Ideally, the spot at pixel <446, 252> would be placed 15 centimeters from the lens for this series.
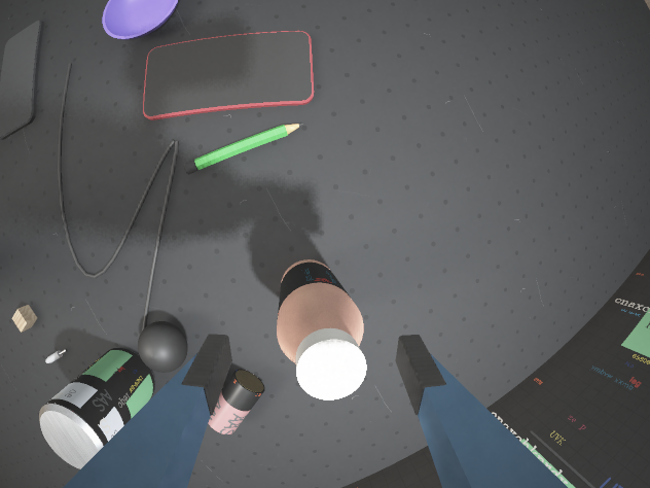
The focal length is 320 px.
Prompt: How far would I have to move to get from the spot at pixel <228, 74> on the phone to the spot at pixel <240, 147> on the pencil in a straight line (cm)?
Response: They're about 7.1 centimeters apart.

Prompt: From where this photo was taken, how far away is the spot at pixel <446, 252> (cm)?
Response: I'd estimate 29.5 centimeters.

